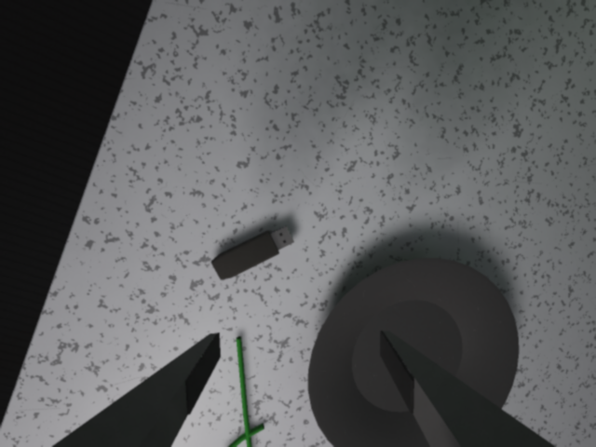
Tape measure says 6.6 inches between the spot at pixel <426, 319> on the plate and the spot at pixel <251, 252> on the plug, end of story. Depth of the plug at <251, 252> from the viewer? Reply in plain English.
6.8 inches from the camera.
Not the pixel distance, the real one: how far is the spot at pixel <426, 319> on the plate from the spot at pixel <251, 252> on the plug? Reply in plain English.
You said it's 6.6 inches.
